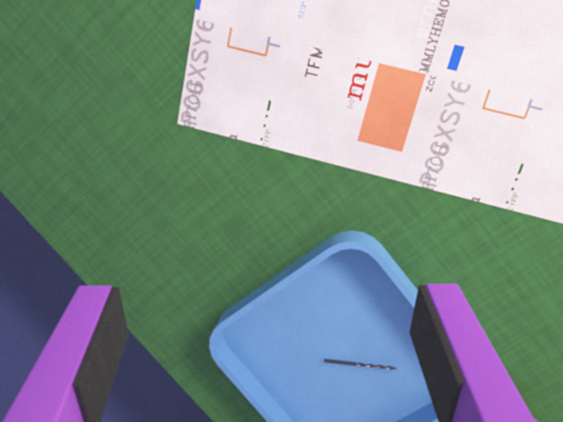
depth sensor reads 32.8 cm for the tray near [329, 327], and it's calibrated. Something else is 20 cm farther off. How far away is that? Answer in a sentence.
That comes to 52.8 cm.
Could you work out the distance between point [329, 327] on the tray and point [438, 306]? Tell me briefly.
Straight line: 23.3 cm.
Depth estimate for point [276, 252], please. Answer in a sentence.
That's 32.1 cm.
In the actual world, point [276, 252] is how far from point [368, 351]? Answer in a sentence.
It comes to 8.8 cm.
